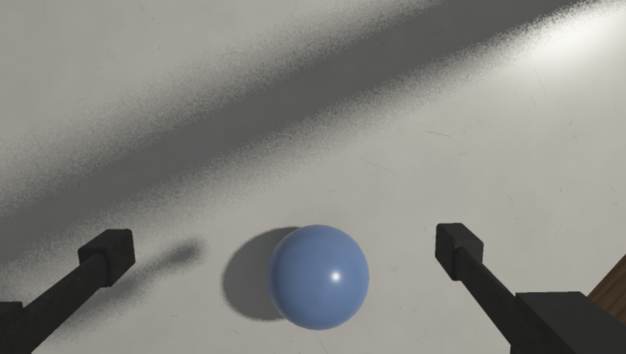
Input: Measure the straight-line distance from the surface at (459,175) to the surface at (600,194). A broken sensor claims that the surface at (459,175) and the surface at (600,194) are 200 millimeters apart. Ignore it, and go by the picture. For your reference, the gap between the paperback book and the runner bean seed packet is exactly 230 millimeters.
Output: 106 millimeters
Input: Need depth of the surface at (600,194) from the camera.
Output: 300 millimeters
